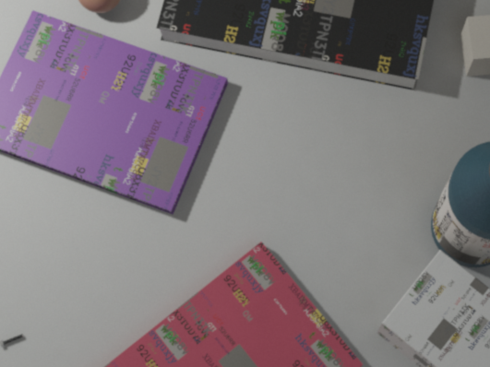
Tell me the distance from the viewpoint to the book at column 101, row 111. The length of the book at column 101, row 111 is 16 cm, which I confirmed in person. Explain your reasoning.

Actual span: about 16.0 cm (as stated)
Edges: (1, 73), (200, 146)
Span in pixels = sqrt((200 - 1)^2 + (146 - 73)^2) = 212 px
Focal length: about 1000 px
Distance from the camera = focal length * actual span / span in pixels = 1000 * 16.0 / 212 = 75.5 cm
